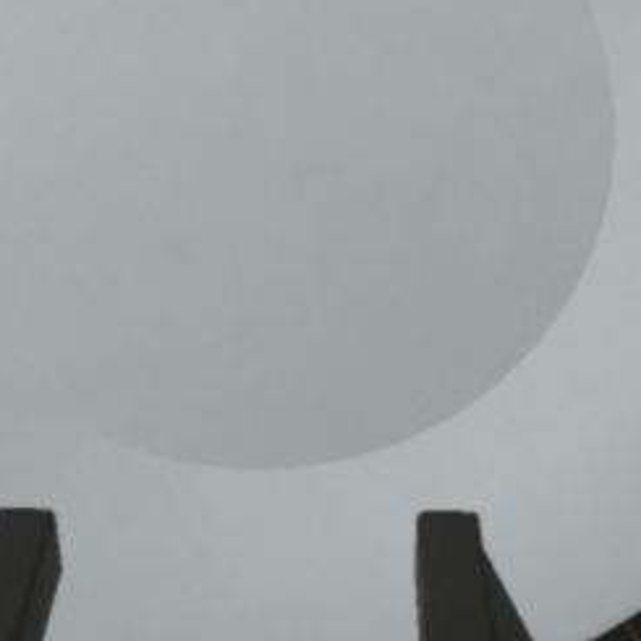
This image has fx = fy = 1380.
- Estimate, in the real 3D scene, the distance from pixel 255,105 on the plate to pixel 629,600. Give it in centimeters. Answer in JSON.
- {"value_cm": 11.9}
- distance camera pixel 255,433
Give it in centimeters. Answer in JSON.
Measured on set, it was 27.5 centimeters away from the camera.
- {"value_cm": 27.5}
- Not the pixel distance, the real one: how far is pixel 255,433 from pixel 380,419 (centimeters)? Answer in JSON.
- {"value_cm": 2.5}
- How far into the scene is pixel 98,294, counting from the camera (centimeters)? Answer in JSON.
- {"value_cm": 26.2}
